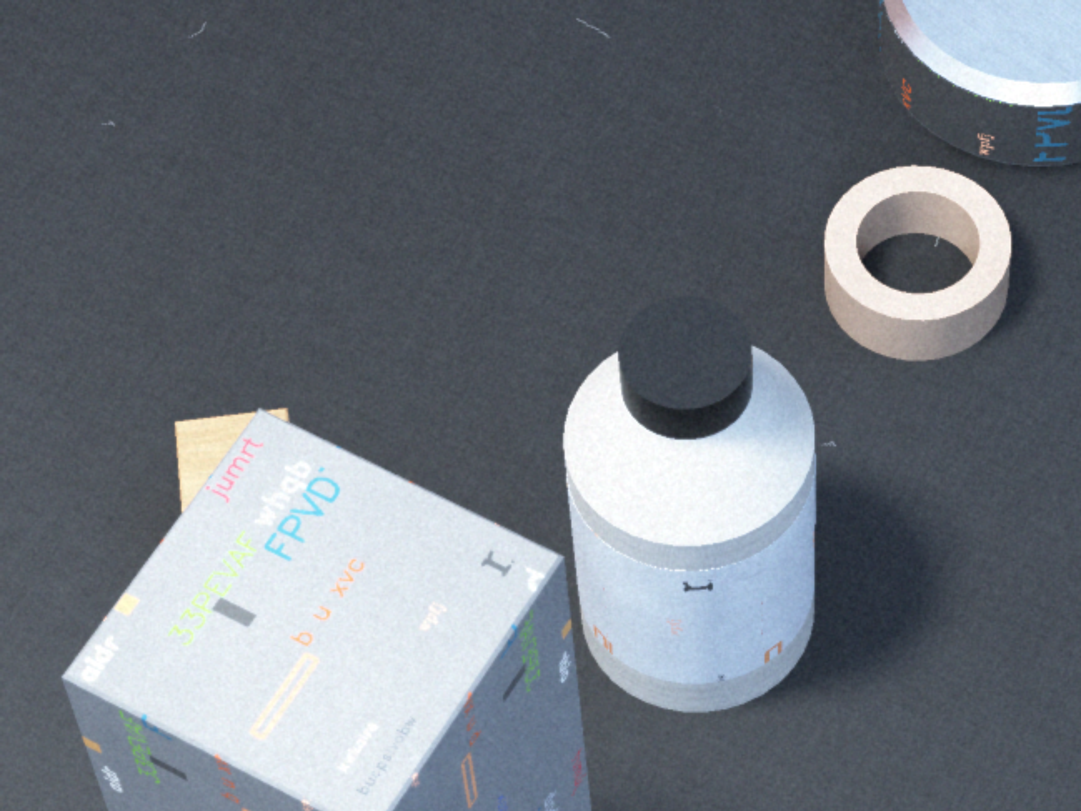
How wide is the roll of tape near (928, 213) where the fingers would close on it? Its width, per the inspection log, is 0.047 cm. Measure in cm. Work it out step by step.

0.047 cm can't be right, so I'll go by the picture.
Depth: about 100.1 cm
Opposite edges: (825, 263), (1008, 263)
Apparent span = 1008 - 825 = 183 px
Focal length: about 3900 px
True span = depth * apparent span / focal length = 100.1 * 183 / 3900 = 4.7 cm
